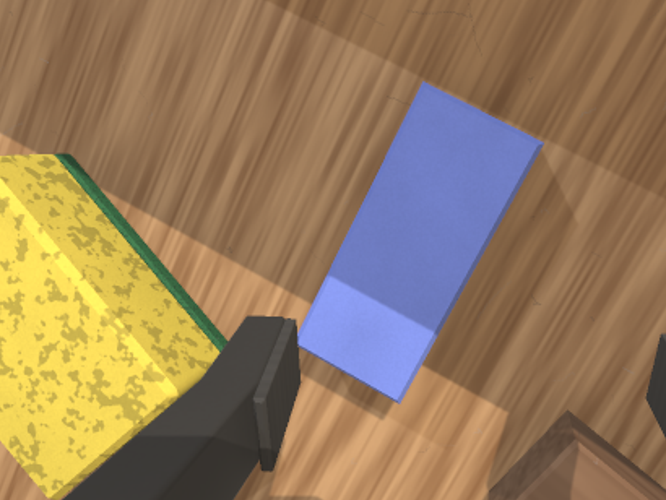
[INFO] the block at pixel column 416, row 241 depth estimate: 144 mm.
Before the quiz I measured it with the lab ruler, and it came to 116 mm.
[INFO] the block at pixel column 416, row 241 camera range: 116 mm.
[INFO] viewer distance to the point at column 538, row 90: 119 mm.
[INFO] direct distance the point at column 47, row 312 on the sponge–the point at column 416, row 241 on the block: 82 mm.
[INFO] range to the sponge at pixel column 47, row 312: 132 mm.
